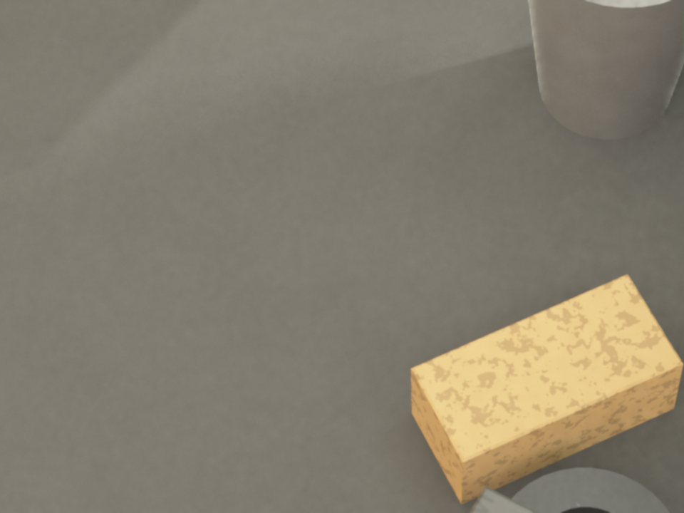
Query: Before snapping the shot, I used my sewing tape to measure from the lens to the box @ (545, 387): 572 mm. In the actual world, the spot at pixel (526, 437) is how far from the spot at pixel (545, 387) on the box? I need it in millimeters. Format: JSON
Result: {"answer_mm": 14}
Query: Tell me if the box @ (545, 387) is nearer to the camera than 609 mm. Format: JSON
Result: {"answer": true}
